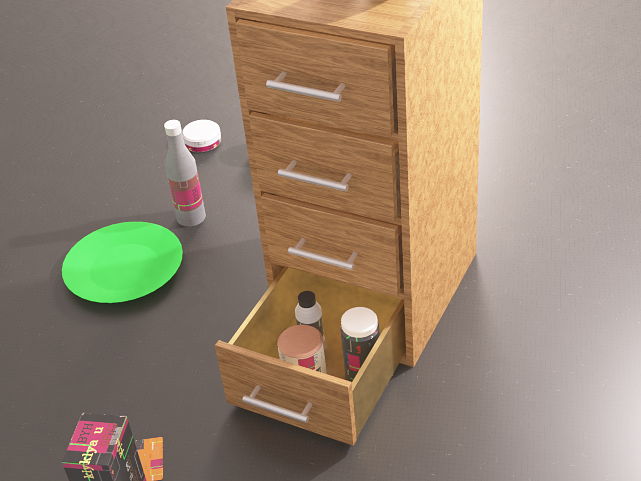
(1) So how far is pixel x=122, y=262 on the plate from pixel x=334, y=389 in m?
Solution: 0.65
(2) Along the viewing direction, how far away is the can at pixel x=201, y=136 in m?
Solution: 2.31
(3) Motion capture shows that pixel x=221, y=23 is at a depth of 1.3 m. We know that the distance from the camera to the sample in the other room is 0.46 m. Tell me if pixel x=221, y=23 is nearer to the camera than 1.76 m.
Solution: Yep.
